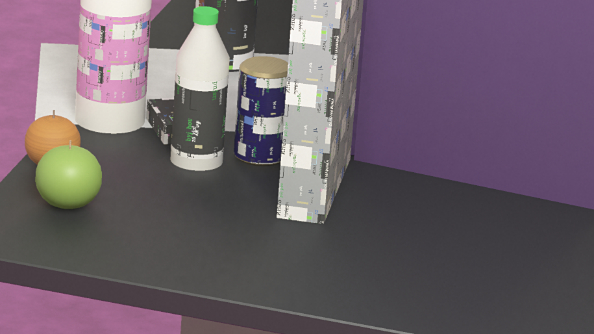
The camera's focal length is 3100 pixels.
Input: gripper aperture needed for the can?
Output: 0.06 m
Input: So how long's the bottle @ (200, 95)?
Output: 0.2 m
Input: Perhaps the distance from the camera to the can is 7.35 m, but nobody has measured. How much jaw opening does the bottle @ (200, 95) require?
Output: 0.06 m
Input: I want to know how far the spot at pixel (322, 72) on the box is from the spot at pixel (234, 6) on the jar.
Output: 0.48 m
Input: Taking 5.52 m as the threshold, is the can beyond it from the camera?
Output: no
